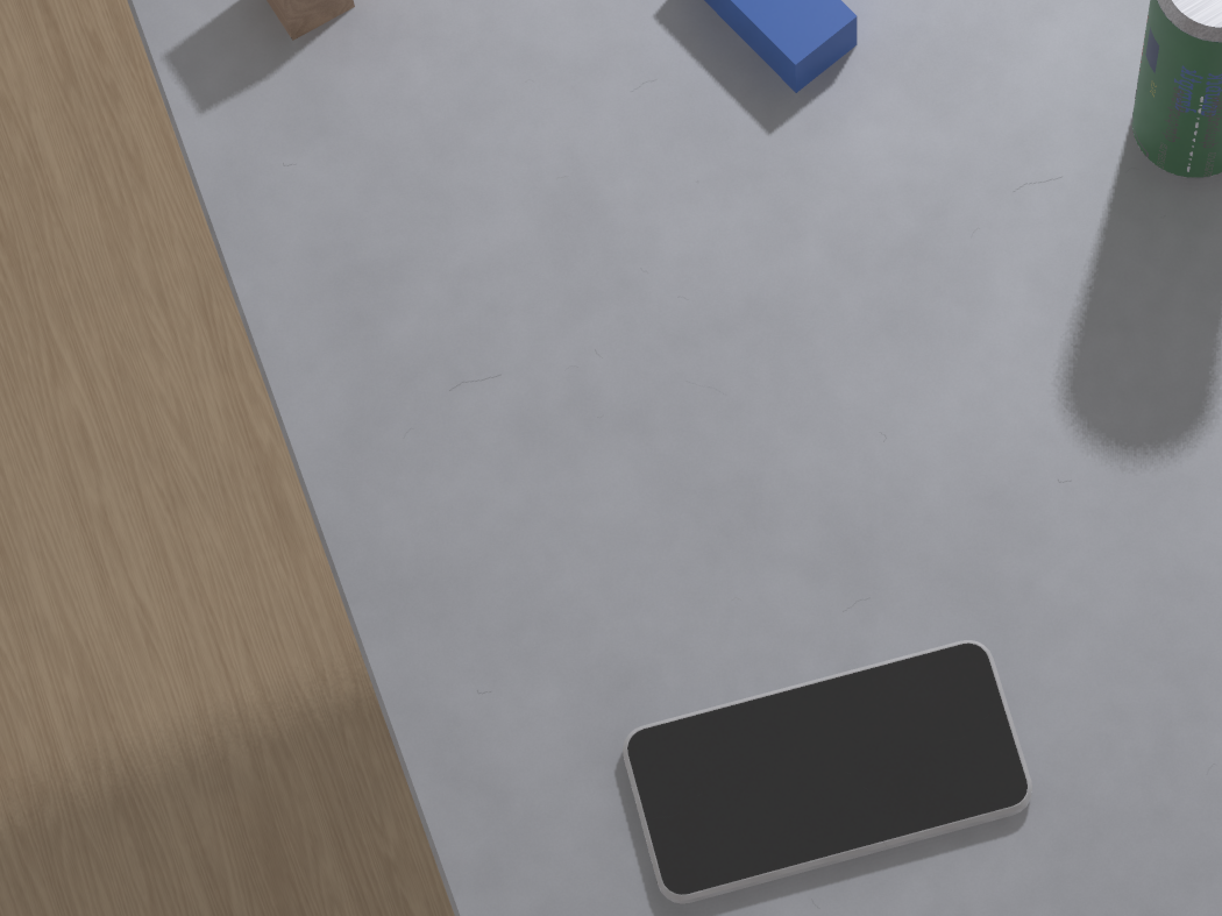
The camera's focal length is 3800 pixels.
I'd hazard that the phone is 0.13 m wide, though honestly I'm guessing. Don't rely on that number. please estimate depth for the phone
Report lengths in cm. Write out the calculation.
True size ≈ 7.5 cm
Edge pixels: (804, 683), (851, 858)
Apparent size = √((851 - 804)² + (858 - 683)²) = 181 px
Distance = focal length · true size / apparent size = 3800 · 7.5 / 181 = 157.5 cm
